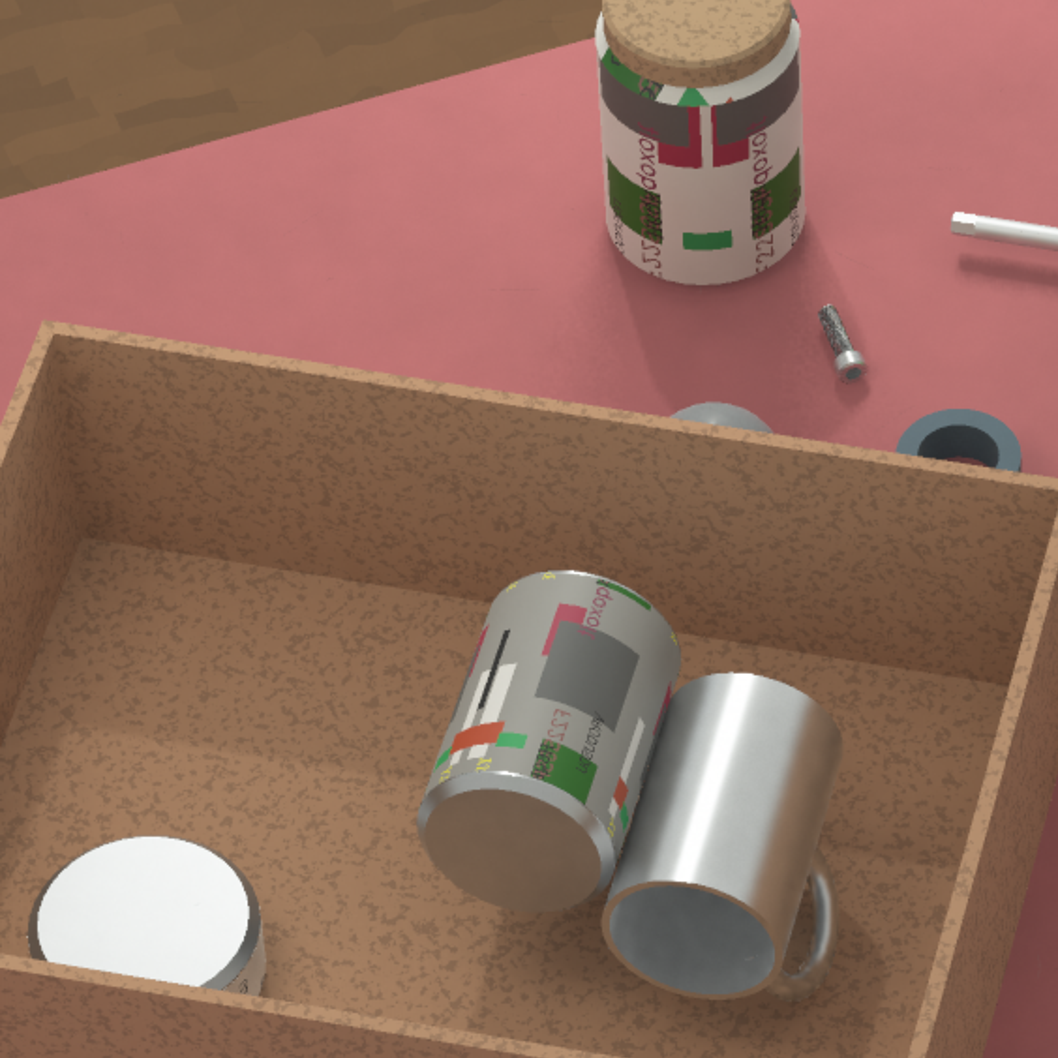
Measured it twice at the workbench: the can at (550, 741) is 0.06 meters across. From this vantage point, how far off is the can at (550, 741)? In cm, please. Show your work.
Actual span ≈ 6.0 cm (as stated)
Endpoints: (454, 709), (646, 773)
Span in the image = √((646 - 454)² + (773 - 709)²) = 202 px
Focal length ≈ 7690 px
Depth = focal length × actual span / span in the image = 7690 × 6.0 / 202 = 228.4 cm
